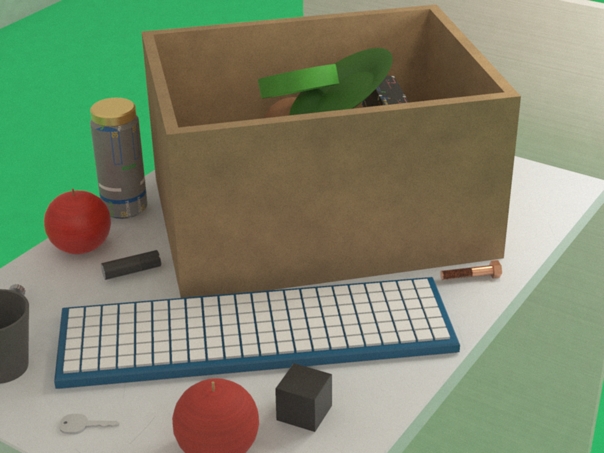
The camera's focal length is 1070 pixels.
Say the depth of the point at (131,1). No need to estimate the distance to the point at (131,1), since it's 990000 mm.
It looks closer to 4740 mm, so I'd double-check that 990000 mm.

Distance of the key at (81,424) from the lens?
1076 mm

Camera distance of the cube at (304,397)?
1048 mm

